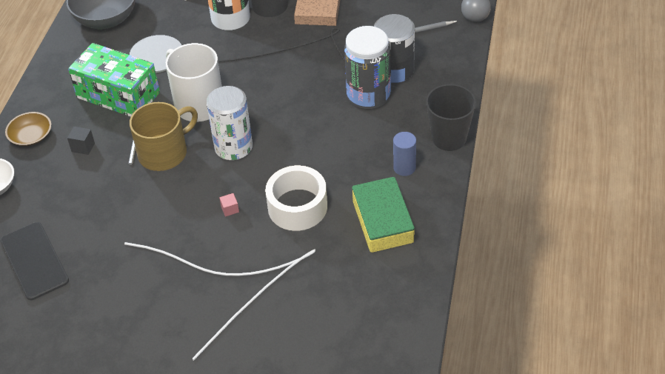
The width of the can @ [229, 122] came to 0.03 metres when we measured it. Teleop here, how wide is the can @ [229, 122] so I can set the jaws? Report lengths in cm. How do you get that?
Real size = 3.0 cm (given)
No estimate is needed, so the answer is 3.0 cm.
